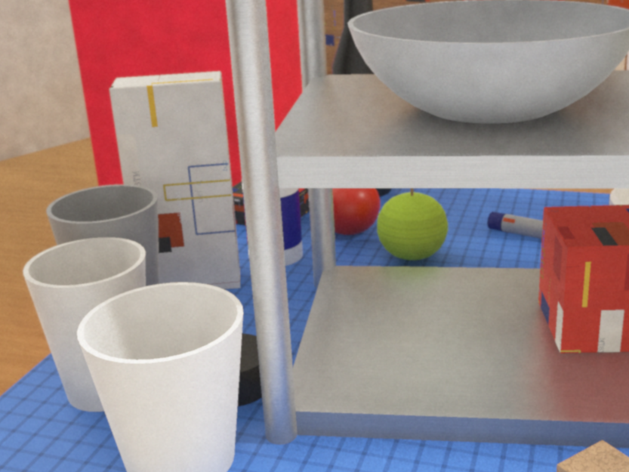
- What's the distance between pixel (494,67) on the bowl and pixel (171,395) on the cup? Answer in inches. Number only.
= 9.2
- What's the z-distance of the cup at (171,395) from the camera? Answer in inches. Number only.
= 16.2
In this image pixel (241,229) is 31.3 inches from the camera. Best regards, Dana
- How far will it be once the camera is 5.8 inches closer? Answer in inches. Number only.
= 25.5
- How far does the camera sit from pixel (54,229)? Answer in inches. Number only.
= 22
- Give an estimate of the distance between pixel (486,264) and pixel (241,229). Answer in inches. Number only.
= 9.7
